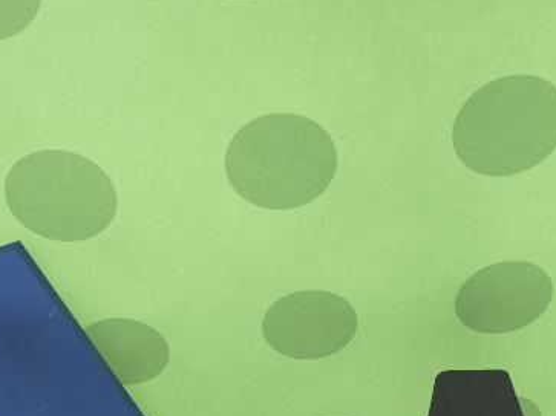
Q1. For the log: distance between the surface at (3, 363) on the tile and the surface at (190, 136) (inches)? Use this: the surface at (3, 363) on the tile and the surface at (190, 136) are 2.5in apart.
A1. According to the information above, 2.5in.

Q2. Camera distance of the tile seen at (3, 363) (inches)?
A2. Depth: 5.7in.

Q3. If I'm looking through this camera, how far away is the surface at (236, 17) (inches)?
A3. It's 4.4in away.

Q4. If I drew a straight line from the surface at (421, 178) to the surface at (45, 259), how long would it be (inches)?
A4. I get 2.8in.

